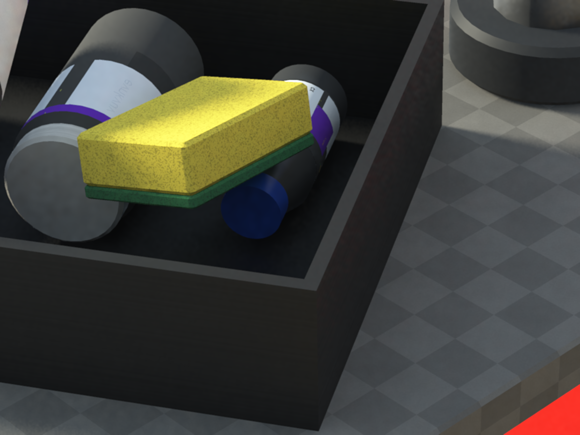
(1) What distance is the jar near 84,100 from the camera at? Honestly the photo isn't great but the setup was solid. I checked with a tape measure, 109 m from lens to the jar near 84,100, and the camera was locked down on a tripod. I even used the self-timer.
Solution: Roughly 109 cm. The 109 m figure must have the wrong number or unit.
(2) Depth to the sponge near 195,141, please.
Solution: The camera is 100 cm from the sponge near 195,141.
